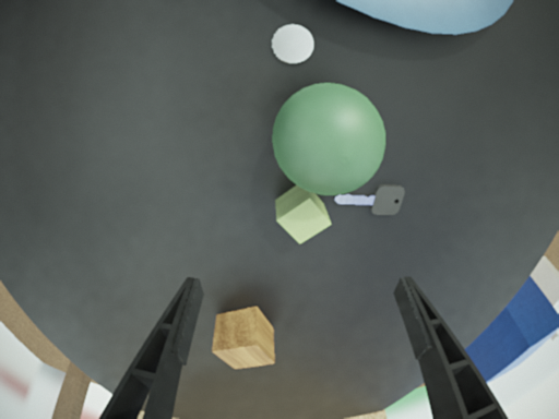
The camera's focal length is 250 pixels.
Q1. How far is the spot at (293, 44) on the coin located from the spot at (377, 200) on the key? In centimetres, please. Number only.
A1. 11.6

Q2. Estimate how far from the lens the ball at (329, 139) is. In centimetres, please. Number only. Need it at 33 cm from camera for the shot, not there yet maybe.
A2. 9.4

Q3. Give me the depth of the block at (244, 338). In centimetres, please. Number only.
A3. 20.3

